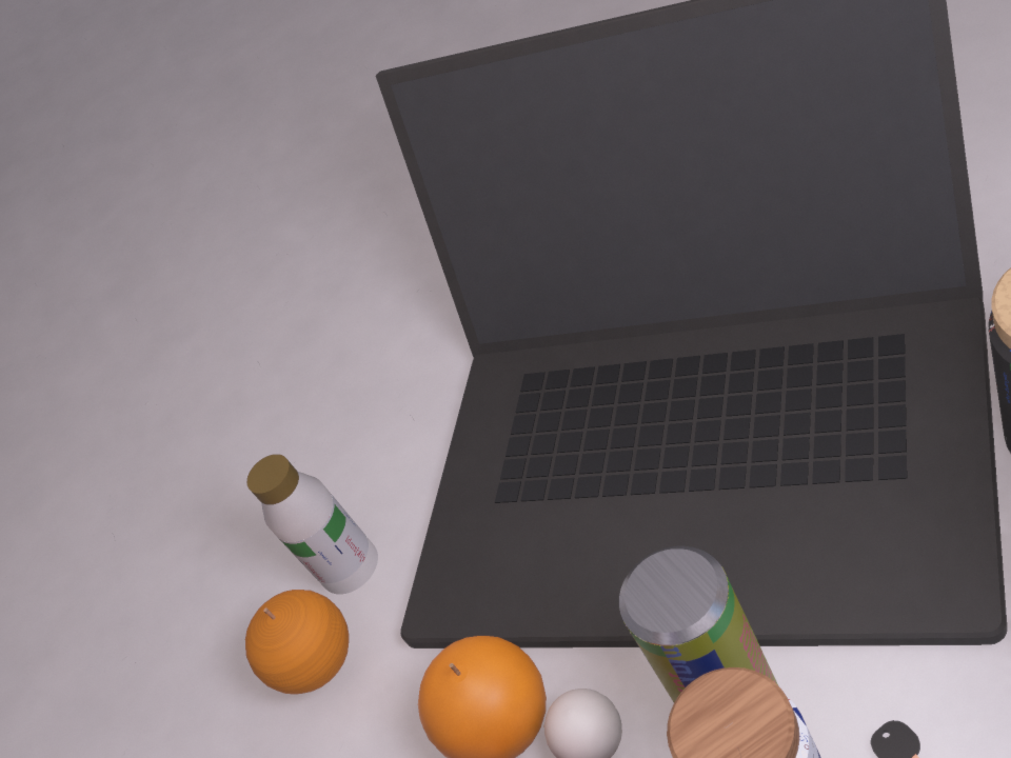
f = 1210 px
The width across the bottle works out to 43 mm.
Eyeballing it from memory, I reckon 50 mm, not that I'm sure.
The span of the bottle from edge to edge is 43 mm.
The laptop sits 834 mm from the camera.
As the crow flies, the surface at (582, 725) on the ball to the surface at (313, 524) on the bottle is 226 mm.
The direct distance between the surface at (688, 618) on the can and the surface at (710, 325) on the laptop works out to 320 mm.
